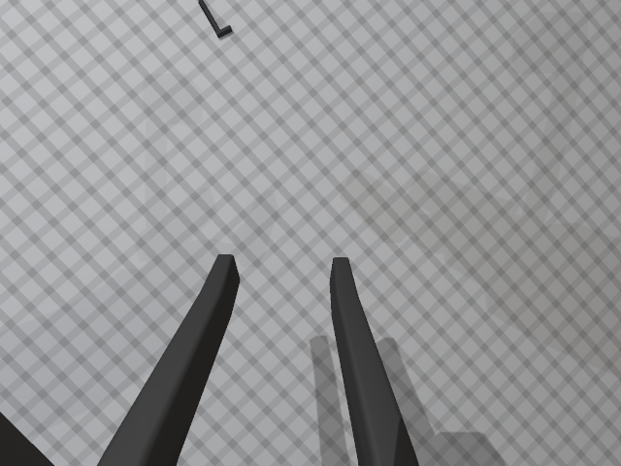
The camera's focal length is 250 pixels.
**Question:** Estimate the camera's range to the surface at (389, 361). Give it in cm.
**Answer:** Maybe 24 cm.

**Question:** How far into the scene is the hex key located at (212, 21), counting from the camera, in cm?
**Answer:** Close to 23 cm.

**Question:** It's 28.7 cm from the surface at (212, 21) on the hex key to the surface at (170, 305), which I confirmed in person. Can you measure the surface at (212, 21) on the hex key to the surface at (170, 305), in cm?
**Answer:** It comes to 28.7 cm.

